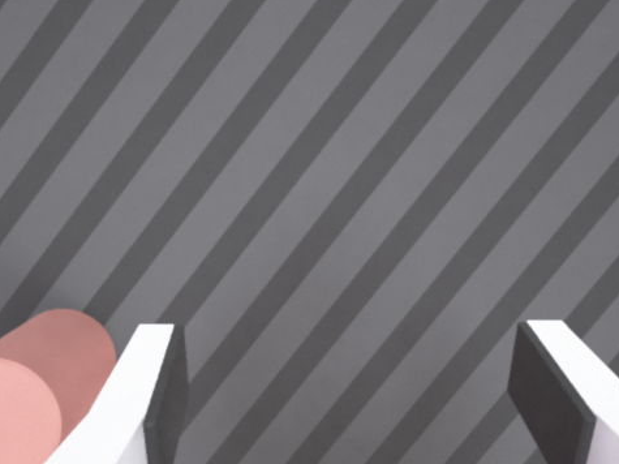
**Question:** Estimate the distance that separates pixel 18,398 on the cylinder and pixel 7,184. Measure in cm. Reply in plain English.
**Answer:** Around 8.8 cm.

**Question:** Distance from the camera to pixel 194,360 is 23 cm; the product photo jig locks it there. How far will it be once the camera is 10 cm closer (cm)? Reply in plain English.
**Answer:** That comes to 13 cm.

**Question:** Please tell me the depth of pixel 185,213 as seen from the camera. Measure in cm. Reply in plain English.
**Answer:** 22.2 cm from the camera.

